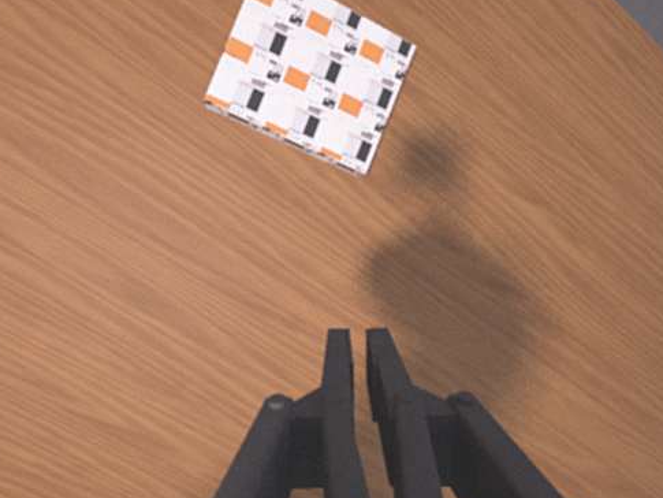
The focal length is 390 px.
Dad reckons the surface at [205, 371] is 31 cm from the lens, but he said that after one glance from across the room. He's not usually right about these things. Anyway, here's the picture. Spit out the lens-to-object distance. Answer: 38 cm
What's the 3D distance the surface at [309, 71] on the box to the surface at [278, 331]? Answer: 25 cm
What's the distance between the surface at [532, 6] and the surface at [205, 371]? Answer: 52 cm
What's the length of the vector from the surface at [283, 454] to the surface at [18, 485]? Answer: 40 cm
